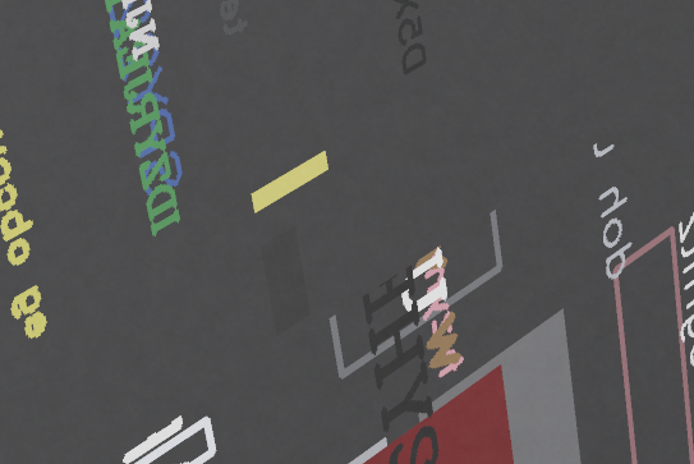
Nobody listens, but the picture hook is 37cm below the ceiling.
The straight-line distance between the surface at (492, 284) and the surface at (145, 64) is 6cm.
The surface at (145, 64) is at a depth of 22cm.
